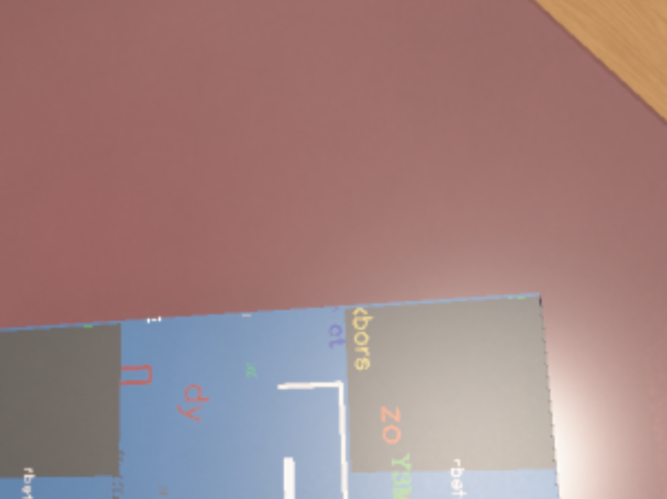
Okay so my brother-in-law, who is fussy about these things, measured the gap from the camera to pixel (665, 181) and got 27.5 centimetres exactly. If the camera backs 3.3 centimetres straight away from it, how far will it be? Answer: Going by the figure you gave, it's 30.8 centimetres.
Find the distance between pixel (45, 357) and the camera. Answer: That's 29.7 centimetres.
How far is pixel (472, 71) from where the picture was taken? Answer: 29.6 centimetres from the camera.
